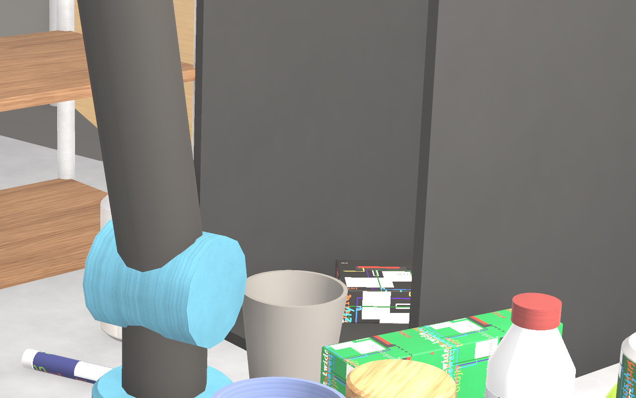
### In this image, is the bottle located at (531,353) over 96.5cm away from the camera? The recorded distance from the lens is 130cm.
Yes.

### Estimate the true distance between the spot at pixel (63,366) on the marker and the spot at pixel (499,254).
45.3cm.

